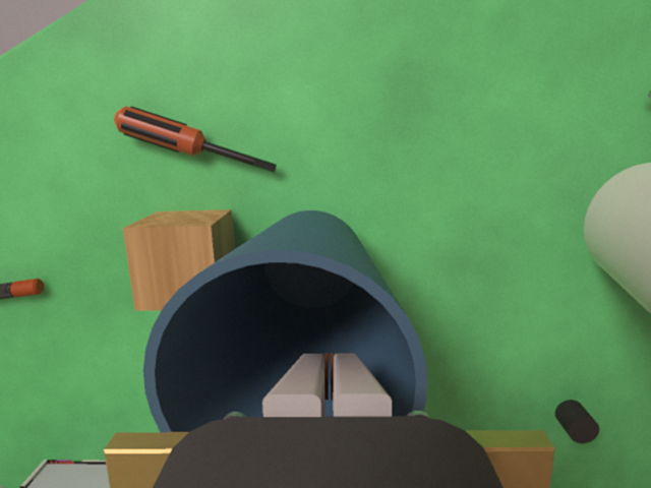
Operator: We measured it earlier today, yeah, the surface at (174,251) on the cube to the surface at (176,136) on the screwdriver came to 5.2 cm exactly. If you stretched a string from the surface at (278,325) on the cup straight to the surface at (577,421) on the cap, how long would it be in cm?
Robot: About 15.7 cm.
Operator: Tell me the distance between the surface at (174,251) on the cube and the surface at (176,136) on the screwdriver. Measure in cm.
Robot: 5.2 cm.
